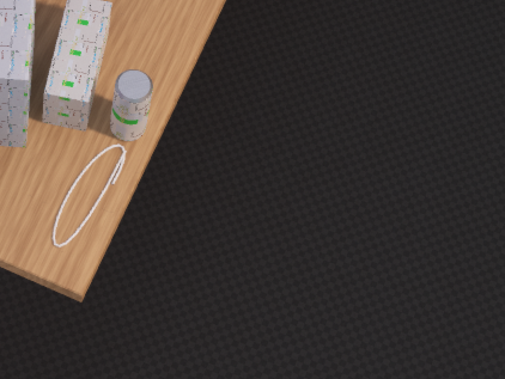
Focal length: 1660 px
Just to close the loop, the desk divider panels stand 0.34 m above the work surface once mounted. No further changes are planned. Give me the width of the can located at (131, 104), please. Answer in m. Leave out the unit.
0.05
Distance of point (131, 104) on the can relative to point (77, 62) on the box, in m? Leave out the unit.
0.11
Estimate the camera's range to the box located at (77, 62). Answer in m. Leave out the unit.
2.36
